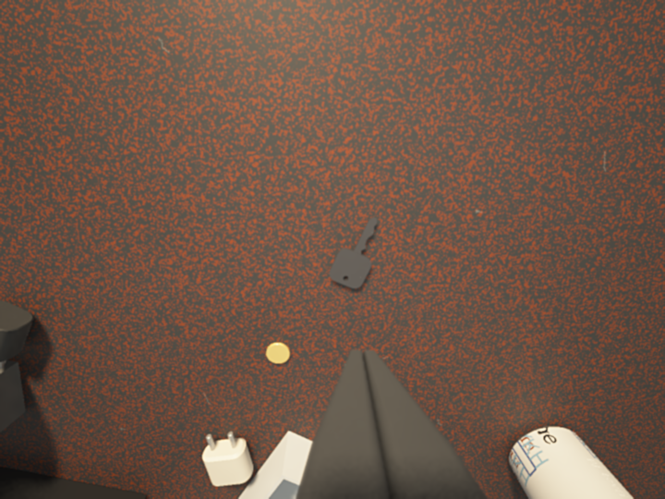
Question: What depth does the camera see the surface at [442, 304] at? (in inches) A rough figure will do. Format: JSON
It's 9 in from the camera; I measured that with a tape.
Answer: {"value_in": 9}

